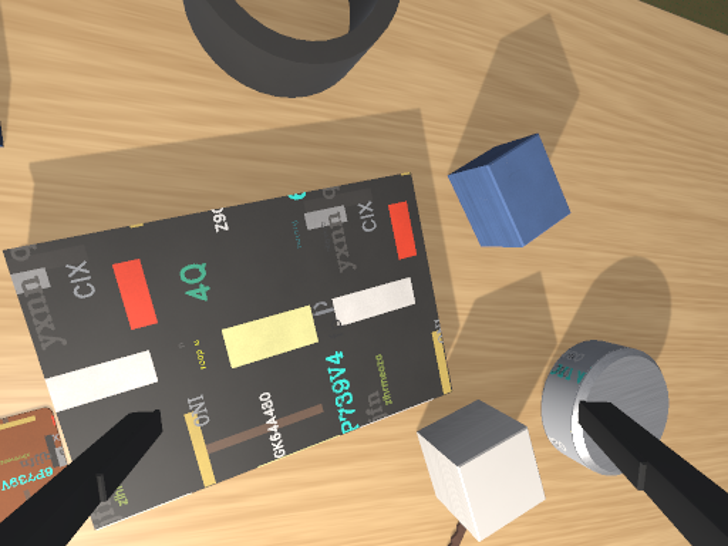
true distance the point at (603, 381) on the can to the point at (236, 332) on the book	22.5 centimetres
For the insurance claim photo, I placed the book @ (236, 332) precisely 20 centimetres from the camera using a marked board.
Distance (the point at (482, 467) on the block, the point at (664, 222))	22.6 centimetres
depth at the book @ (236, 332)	20 centimetres
